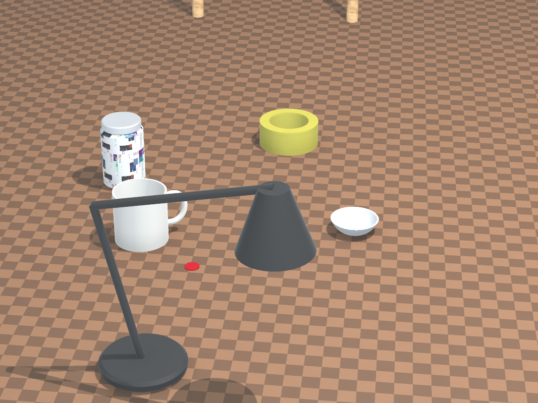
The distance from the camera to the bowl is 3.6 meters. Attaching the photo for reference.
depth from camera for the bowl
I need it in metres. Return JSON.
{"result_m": 3.6}
